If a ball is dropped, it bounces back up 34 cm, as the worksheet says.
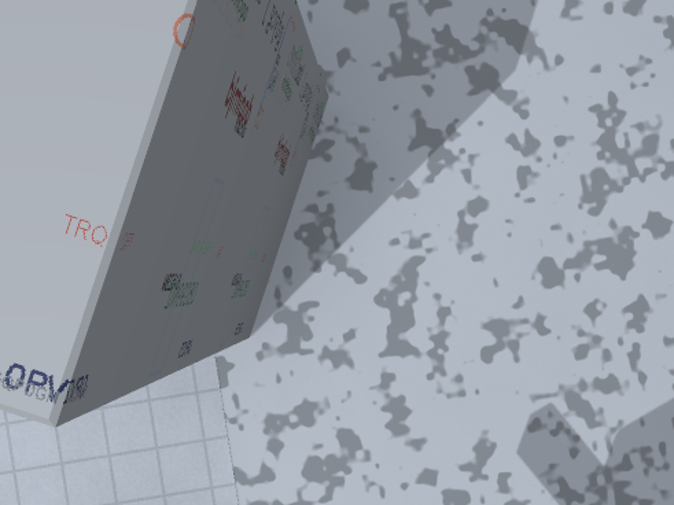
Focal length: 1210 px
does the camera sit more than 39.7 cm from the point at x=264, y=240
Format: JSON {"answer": false}
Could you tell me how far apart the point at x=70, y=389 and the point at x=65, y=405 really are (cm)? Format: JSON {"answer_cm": 0.2}
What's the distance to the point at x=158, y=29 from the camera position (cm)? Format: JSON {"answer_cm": 13.2}
